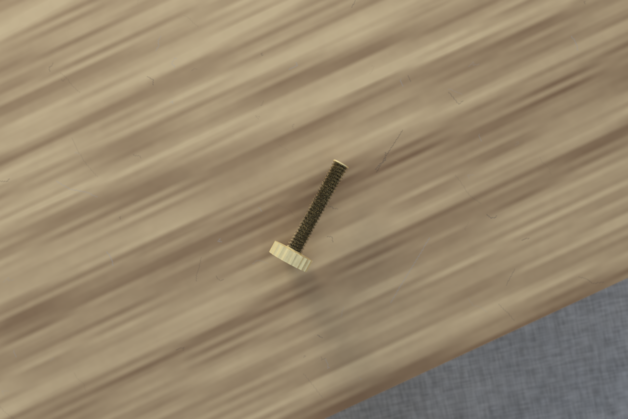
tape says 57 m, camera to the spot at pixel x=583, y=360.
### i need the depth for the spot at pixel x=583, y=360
About 56.7 cm, going by the photo. Is 57 m a typo?

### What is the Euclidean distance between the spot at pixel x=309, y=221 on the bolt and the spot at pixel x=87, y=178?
About 6.6 cm

